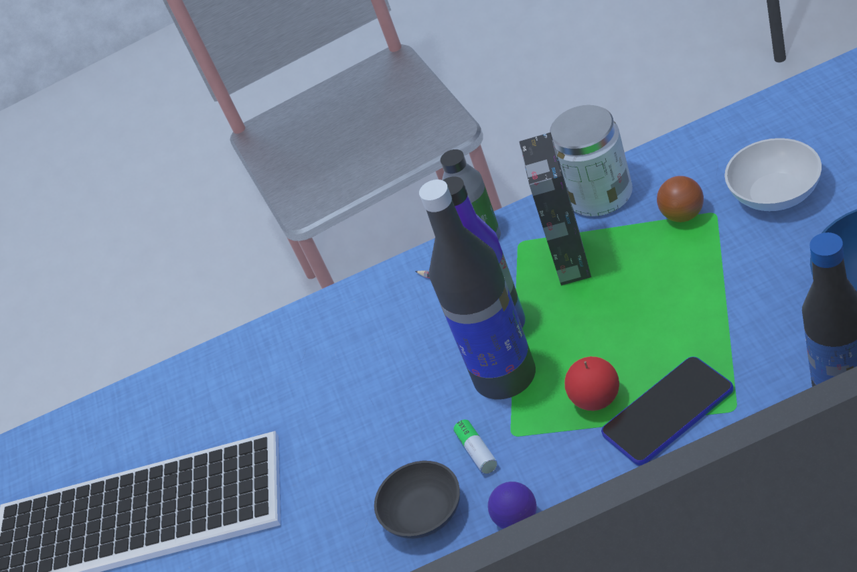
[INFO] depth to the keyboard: 158 cm.
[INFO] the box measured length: 19 cm.
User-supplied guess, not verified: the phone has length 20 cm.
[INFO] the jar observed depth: 165 cm.
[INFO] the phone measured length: 14 cm.
